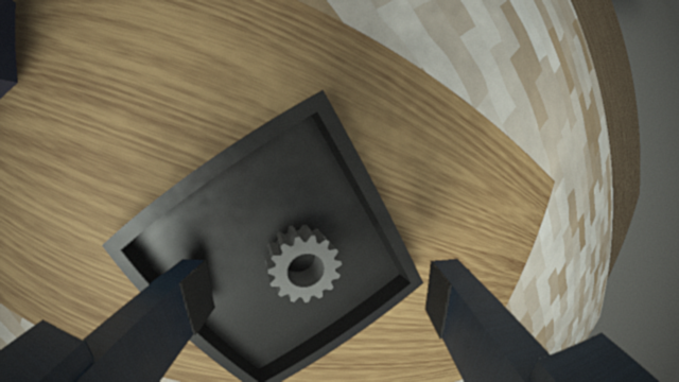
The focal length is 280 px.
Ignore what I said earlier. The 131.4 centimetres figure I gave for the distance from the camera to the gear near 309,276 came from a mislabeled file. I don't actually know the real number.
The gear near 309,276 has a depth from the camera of 11.6 centimetres.
